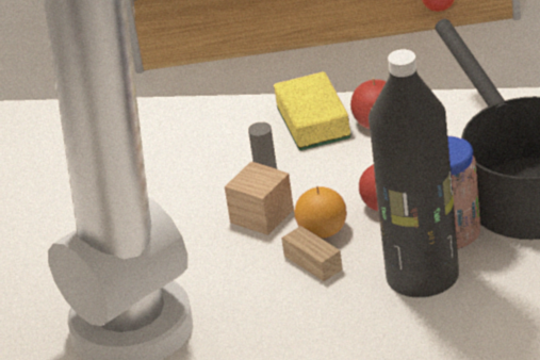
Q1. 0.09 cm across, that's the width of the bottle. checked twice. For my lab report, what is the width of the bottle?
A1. That 0.09 cm doesn't fit this picture. I'd estimate 0.09 m.

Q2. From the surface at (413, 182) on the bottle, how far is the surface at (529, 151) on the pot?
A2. 0.33 m

